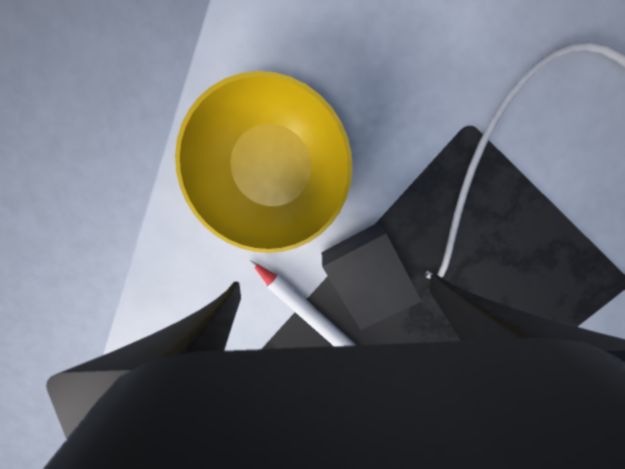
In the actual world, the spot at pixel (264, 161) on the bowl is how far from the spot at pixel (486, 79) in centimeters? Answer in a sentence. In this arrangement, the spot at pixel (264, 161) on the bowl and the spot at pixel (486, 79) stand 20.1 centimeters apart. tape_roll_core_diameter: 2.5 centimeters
It comes to 20.1 centimeters.
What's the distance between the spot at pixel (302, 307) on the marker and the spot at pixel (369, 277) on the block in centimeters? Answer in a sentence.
I get 7.8 centimeters.
